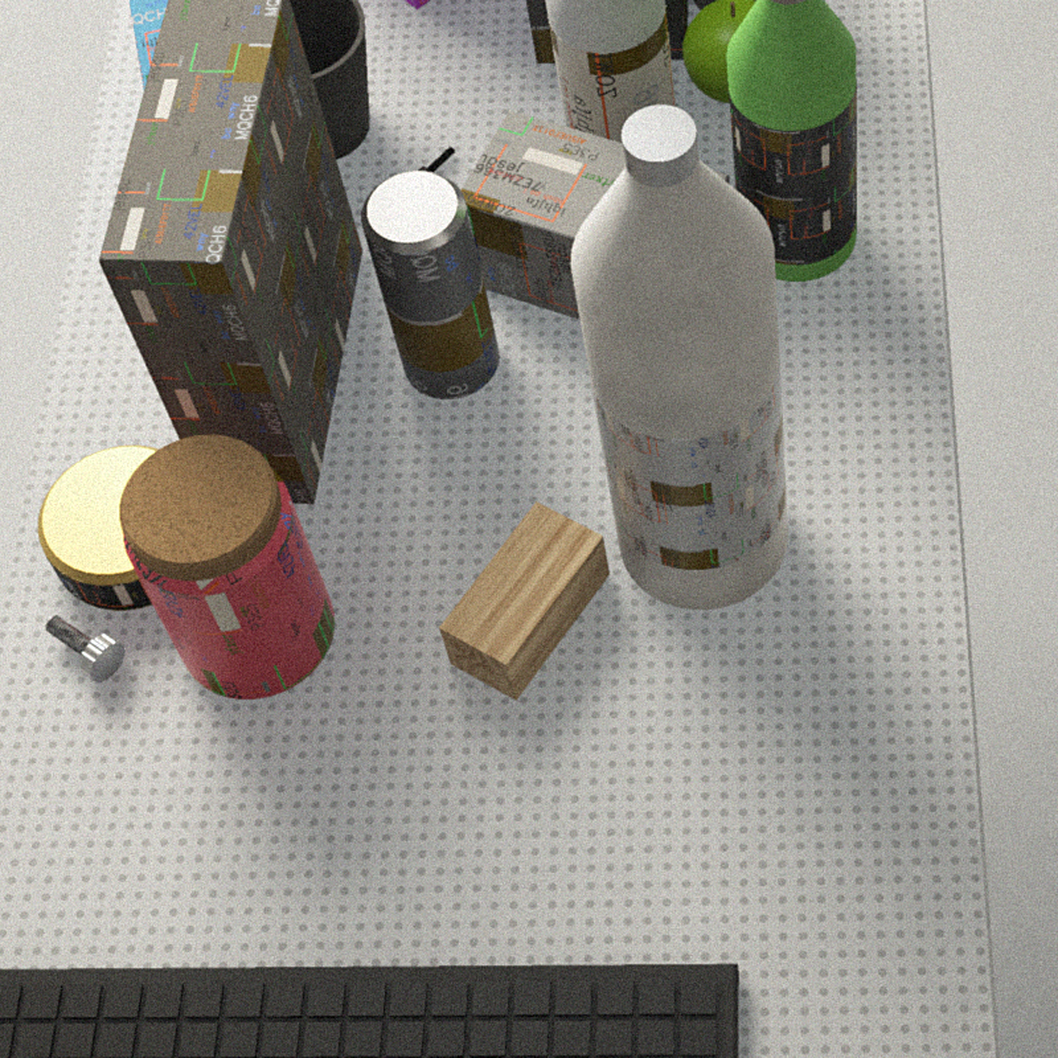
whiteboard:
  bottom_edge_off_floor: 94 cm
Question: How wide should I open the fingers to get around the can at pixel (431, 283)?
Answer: 5.1 cm

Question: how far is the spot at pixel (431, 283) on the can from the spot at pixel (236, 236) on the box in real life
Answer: 12.5 cm

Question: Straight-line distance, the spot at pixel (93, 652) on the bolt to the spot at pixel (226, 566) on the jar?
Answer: 13.7 cm

